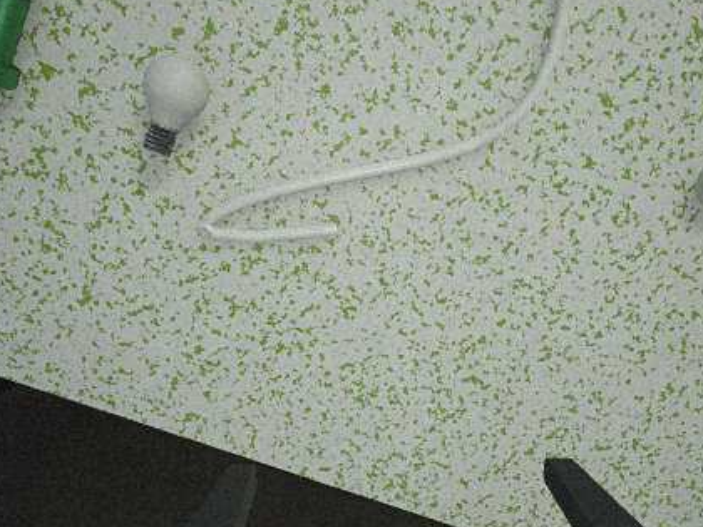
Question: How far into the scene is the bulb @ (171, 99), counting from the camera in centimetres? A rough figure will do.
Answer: In camera coordinates, the bulb @ (171, 99) has a depth of 19 cm.

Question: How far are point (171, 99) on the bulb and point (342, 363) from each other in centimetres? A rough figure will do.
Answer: The Euclidean distance from point (171, 99) on the bulb to point (342, 363) measures 14 cm.

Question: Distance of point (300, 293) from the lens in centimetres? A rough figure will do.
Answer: Point (300, 293) sits 23 cm from the camera.

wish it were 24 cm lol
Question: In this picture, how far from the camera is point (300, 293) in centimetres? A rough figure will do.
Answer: Relative to the camera, point (300, 293) sits at a depth of 23 cm.

